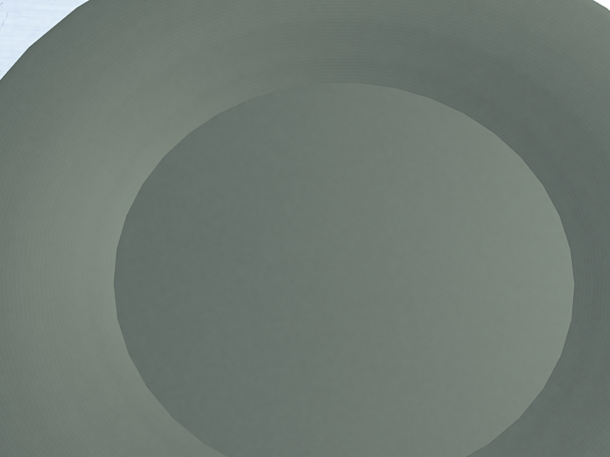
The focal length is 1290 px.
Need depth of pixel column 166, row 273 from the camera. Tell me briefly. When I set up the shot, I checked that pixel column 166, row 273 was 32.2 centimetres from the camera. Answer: 32.2 centimetres.
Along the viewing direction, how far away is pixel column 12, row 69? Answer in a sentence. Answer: It's 33.6 centimetres away.
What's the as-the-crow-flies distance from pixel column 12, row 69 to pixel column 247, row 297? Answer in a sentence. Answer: It comes to 8.7 centimetres.
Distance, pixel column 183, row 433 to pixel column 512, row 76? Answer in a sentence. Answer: I get 13 centimetres.
